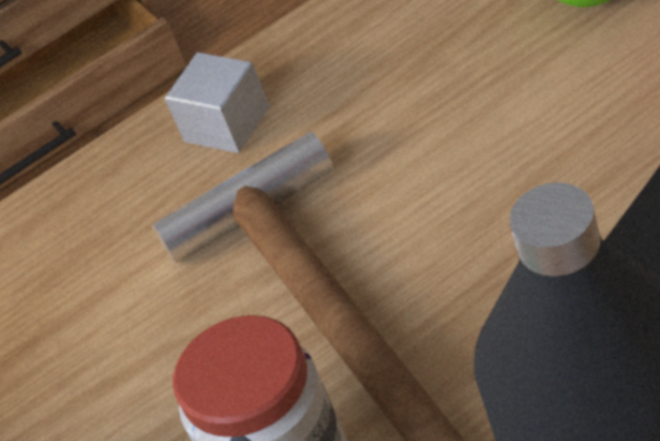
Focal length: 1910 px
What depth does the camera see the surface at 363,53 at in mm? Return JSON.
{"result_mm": 1219}
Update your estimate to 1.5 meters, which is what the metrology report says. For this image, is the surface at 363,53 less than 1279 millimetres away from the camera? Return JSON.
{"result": false}
